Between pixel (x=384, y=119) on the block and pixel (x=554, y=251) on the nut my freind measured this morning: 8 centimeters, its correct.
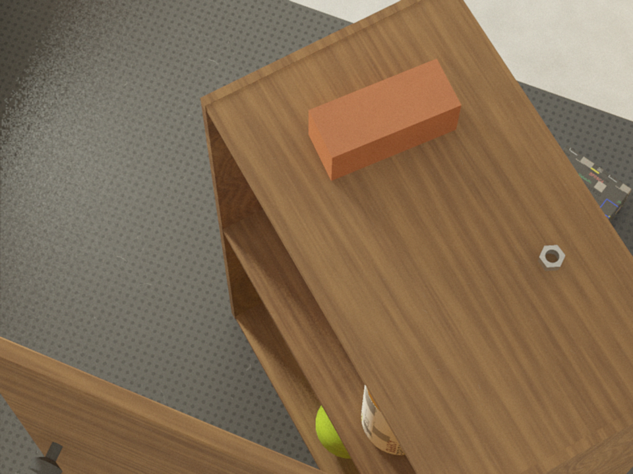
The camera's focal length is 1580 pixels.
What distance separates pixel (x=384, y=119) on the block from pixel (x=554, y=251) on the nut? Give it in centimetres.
8 centimeters.
